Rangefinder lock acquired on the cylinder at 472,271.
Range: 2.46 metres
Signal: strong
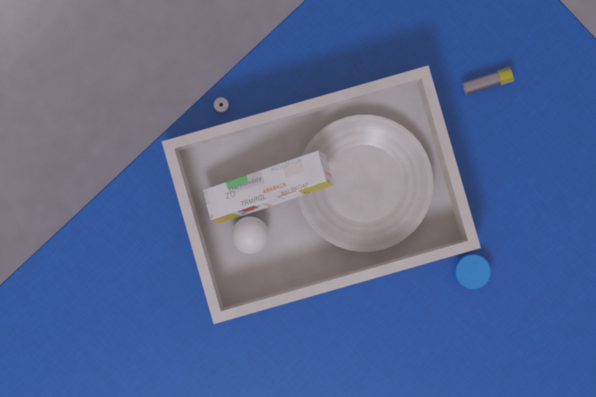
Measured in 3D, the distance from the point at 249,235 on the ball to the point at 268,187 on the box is 0.09 metres.
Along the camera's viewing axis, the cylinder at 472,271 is 2.46 metres out.
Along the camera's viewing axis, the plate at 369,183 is 2.48 metres out.
